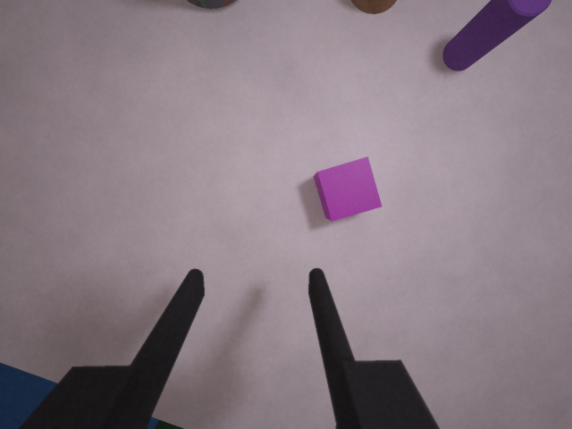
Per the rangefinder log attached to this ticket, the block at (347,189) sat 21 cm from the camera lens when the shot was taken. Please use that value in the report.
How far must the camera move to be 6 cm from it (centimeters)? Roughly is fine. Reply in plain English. It works out to 15 cm.
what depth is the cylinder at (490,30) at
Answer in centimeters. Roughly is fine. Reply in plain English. Depth: 19 cm.
